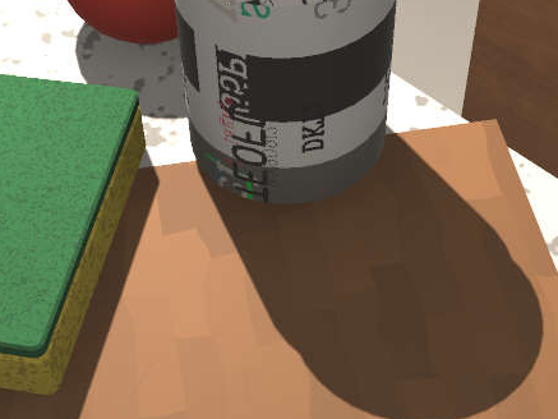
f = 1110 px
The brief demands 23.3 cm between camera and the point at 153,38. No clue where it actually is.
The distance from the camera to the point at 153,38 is 43.5 cm.
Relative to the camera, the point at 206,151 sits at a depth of 39.1 cm.
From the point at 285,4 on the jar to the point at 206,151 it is 8.1 cm.
